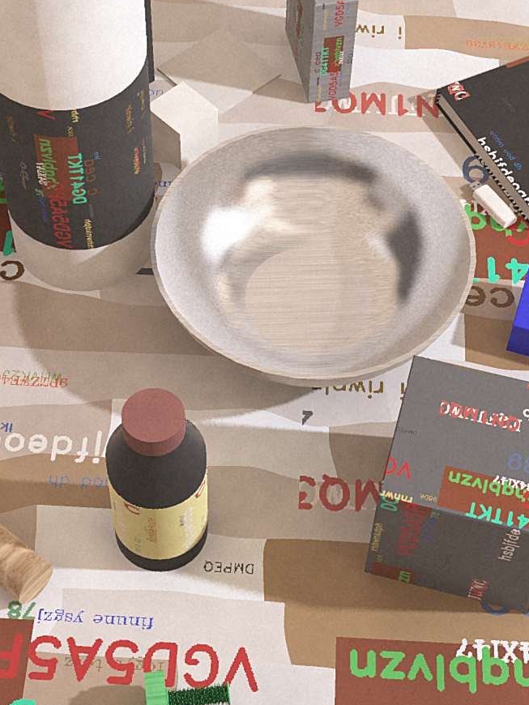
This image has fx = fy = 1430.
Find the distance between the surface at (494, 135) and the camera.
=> That's 91.8 cm.
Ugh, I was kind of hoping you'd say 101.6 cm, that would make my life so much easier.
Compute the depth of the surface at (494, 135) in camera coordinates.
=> Its depth is about 91.8 cm.
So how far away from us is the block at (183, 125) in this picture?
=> Its depth is about 89 cm.
